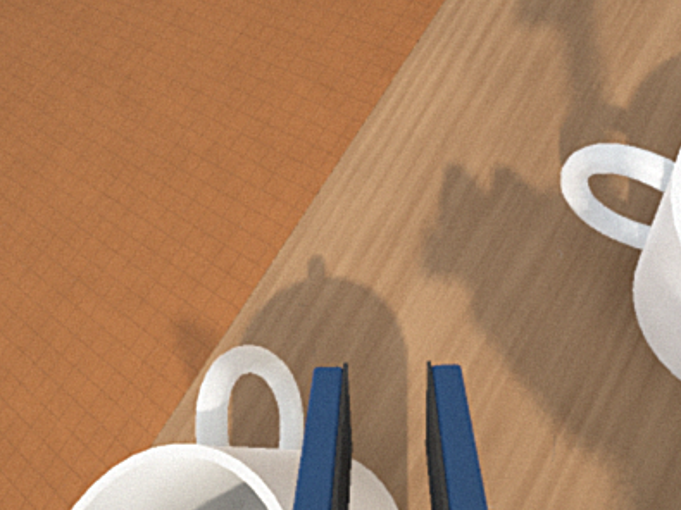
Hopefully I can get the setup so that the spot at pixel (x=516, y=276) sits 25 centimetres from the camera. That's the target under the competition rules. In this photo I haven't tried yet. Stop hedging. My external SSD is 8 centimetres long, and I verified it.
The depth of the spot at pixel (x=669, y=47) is 28 centimetres.
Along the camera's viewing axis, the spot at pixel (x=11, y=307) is 121 centimetres out.
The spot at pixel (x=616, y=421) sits 24 centimetres from the camera.
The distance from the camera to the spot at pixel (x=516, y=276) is 27 centimetres.
